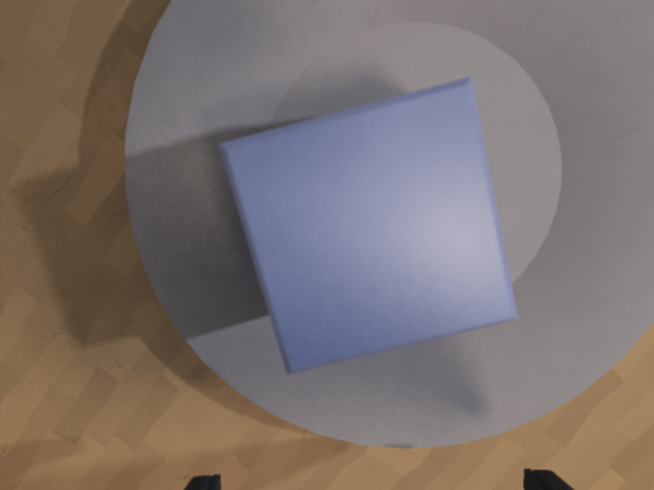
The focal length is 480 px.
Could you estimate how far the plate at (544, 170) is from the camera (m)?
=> 0.14 m
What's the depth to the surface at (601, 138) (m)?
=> 0.13 m
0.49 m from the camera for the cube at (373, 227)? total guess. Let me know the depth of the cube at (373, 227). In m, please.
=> 0.09 m
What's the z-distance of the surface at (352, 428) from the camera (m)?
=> 0.14 m
